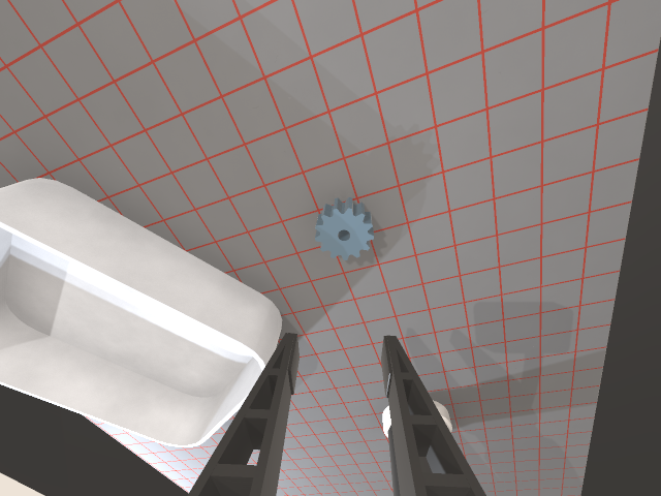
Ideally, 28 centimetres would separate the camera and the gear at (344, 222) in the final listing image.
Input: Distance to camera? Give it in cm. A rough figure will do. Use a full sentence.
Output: Seen from the camera, the gear at (344, 222) lies at a depth of 23 centimetres.
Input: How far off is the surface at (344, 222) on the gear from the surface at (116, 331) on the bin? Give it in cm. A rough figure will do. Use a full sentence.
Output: The distance from the surface at (116, 331) on the bin to the surface at (344, 222) on the gear is 32 centimetres.
